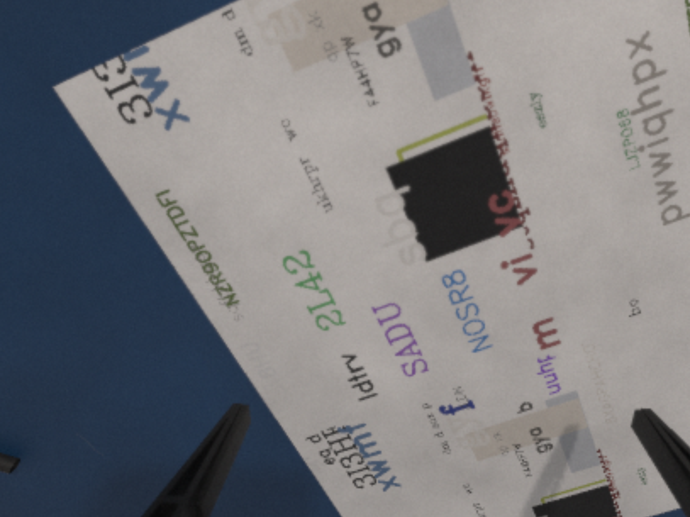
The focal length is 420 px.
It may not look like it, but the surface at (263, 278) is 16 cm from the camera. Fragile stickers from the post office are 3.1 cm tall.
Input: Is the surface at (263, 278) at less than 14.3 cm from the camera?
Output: Nope.
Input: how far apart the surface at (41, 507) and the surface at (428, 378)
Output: Around 18.8 cm.
